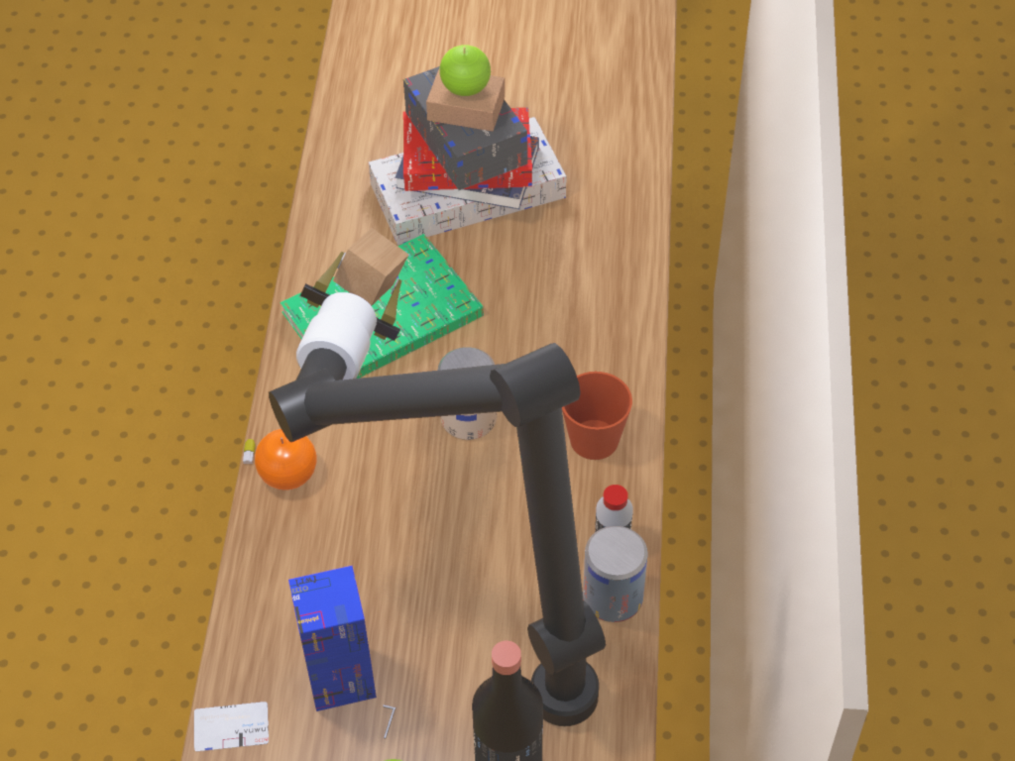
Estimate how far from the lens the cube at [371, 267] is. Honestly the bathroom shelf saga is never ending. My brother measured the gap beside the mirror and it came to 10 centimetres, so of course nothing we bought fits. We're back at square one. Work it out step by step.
Real span ≈ 7.0 cm
Endpoints: (347, 250), (393, 284)
Span in the image = √((393 − 347)² + (284 − 250)²) = 57 px
Focal length ≈ 1780 px
Depth = focal length × real span ÷ span in the image = 1780 × 7.0 ÷ 57 = 218.6 cm
